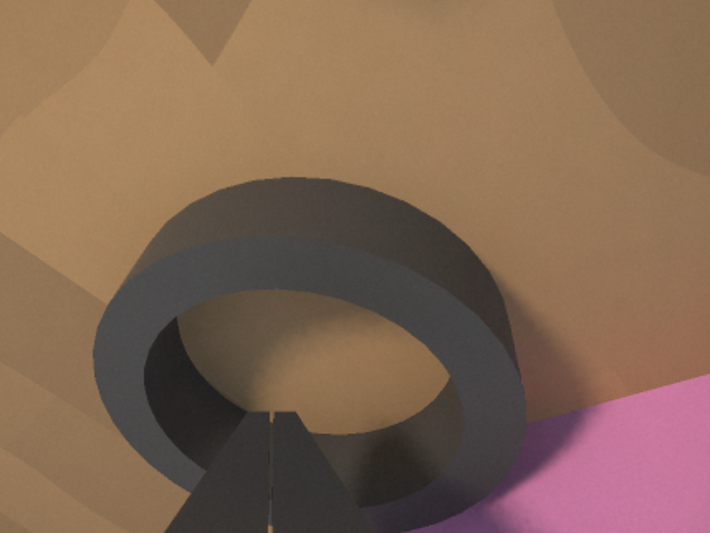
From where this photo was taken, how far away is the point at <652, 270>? The camera is 134 mm from the point at <652, 270>.
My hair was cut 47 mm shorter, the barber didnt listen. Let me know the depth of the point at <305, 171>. The camera is 126 mm from the point at <305, 171>.
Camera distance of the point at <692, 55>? Roughly 106 mm from the viewpoint.
